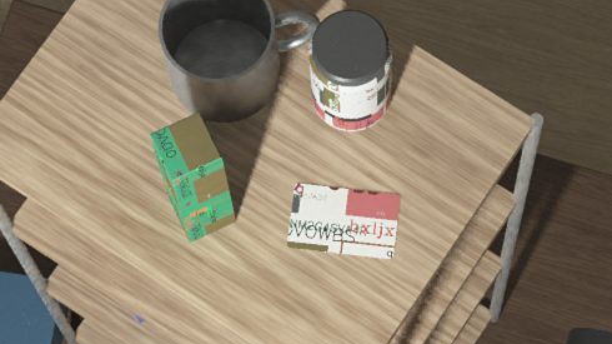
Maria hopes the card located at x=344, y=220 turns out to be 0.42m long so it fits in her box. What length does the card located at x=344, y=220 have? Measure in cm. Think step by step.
Depth ≈ 185.1 cm
Edges: (291, 215), (396, 227)
Span in the image = √((396 - 291)² + (227 - 215)²) = 106 px
Focal length ≈ 2300 px
Real span = depth × span in the image / focal length = 185.1 × 106 / 2300 = 8.5 cm
